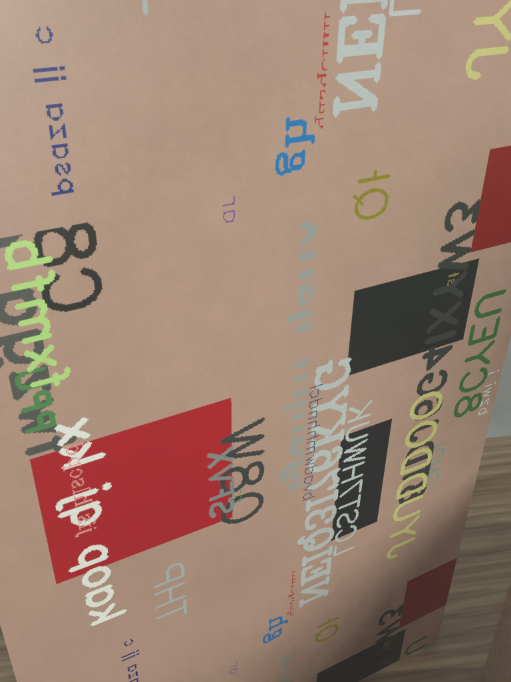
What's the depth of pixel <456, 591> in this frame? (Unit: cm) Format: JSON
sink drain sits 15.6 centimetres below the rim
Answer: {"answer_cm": 37.3}
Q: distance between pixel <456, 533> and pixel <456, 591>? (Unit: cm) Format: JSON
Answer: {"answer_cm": 8.6}
